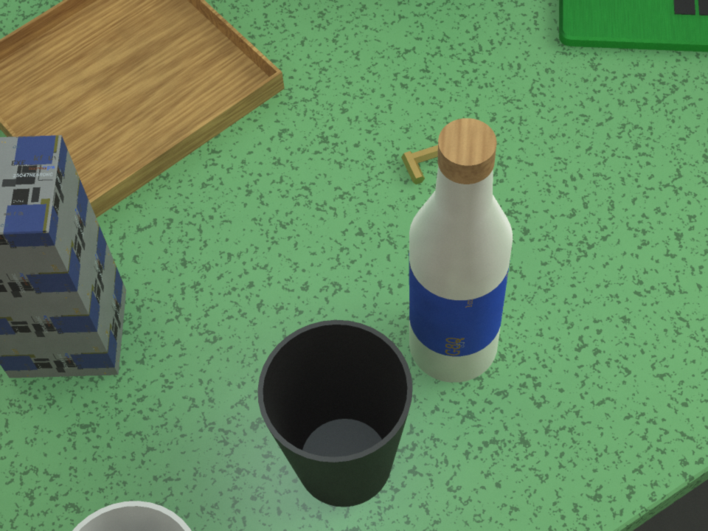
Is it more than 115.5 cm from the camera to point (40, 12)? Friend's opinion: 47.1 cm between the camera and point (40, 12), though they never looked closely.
no
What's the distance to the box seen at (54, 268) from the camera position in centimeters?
approx. 69.5 cm
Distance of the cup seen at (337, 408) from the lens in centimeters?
approx. 78.2 cm
